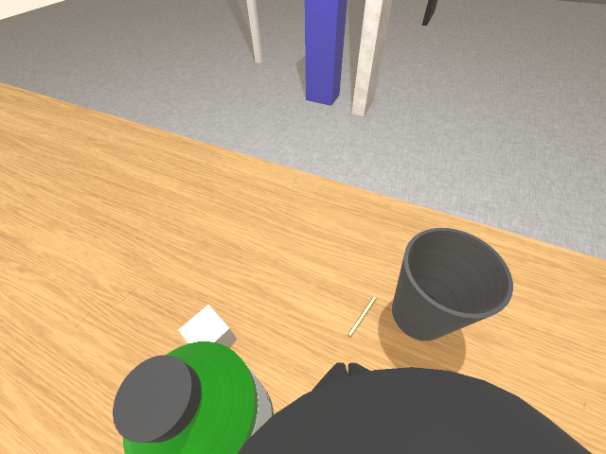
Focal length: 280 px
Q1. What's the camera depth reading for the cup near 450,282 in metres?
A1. 0.257 m

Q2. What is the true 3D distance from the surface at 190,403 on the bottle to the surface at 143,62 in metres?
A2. 2.765 m

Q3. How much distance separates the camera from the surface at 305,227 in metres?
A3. 0.345 m

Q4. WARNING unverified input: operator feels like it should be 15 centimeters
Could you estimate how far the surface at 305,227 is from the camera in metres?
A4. 0.345 m

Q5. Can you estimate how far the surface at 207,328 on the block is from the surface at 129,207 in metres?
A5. 0.23 m

